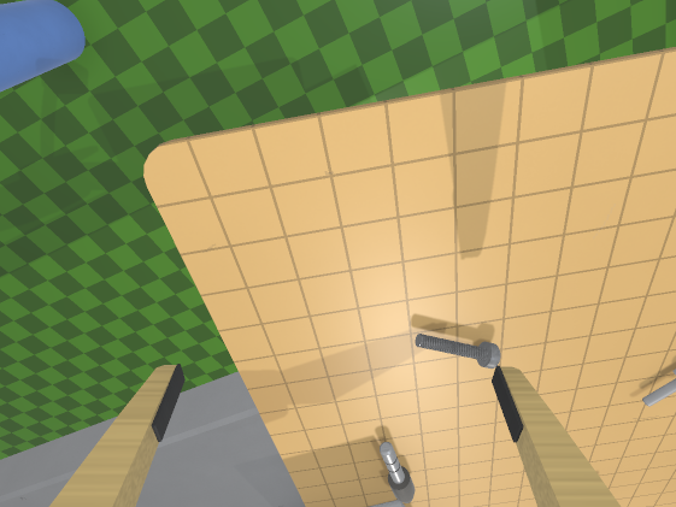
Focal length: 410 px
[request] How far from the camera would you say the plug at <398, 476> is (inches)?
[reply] approximately 7.9 inches
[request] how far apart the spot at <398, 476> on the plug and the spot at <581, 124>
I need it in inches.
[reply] approximately 6.8 inches
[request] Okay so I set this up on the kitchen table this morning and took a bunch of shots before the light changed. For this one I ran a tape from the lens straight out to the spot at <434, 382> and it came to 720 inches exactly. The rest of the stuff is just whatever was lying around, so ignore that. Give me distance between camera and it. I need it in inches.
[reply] Roughly 6.8 inches. The 720 inches figure must have the wrong number or unit.
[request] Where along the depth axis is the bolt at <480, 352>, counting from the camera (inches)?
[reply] approximately 6.1 inches
